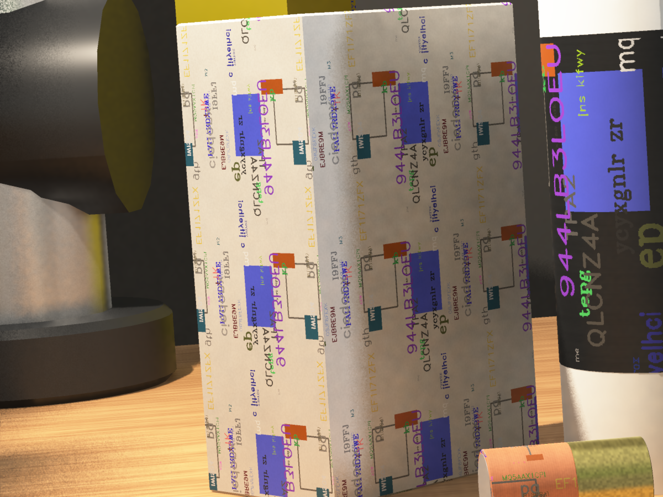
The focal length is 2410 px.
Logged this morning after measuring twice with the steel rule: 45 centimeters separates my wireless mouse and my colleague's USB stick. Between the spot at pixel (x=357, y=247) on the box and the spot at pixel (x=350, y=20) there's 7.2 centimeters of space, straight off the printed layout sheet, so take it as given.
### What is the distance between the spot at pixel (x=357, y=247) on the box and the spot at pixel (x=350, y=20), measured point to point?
7.2 centimeters.

